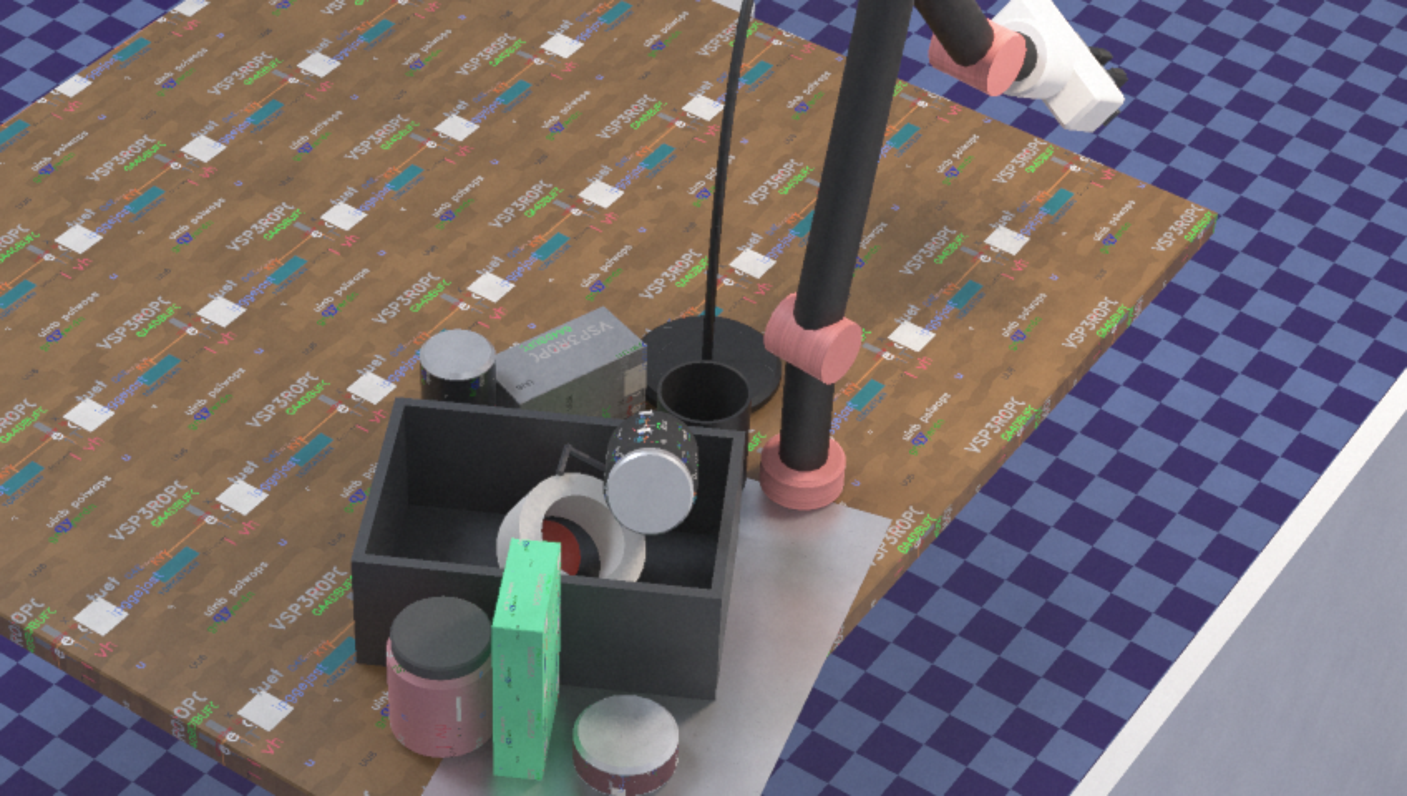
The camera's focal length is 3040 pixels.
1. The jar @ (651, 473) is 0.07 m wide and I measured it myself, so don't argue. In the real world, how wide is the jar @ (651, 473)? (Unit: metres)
0.07 m
